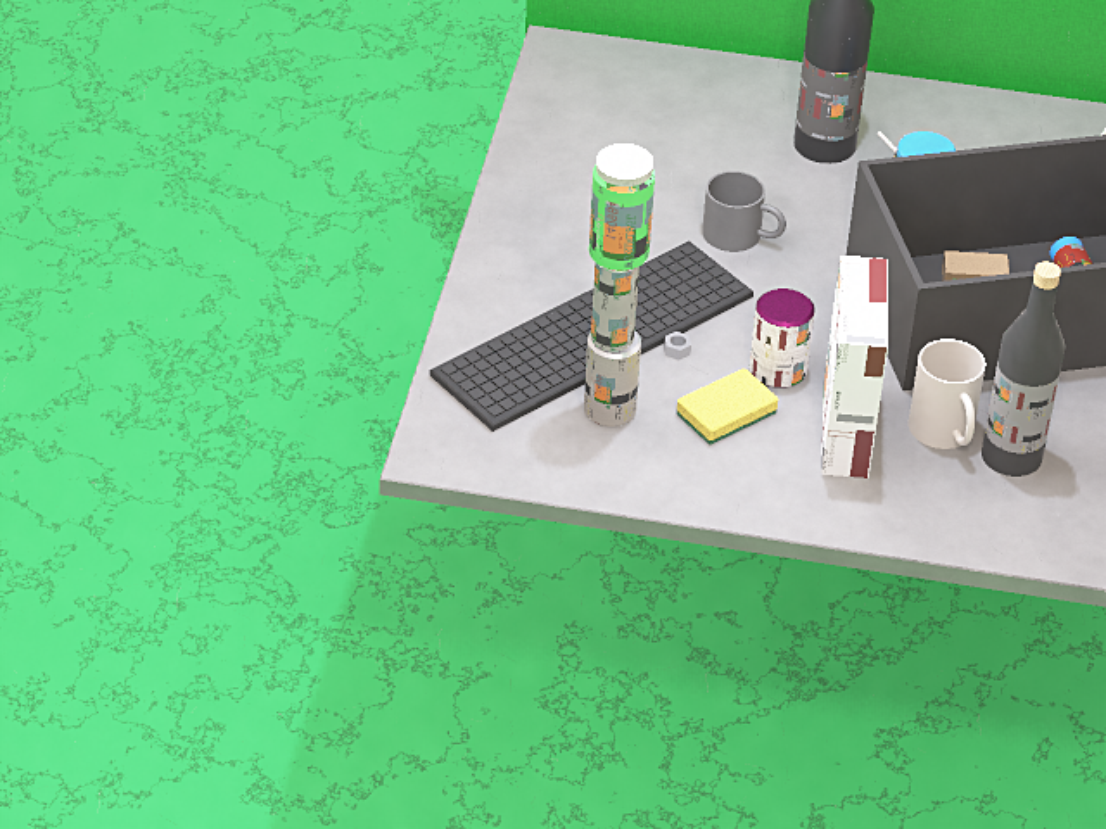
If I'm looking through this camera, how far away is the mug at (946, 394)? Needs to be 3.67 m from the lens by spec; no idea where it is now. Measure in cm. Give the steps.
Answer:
Physical span ≈ 13.5 cm
Edges: (937, 448), (955, 340)
Span in pixels = √((955 − 937)² + (448 − 340)²) = 109 px
Focal length ≈ 2940 px
Depth = focal length × physical span / span in pixels = 2940 × 13.5 / 109 = 364.1 cm
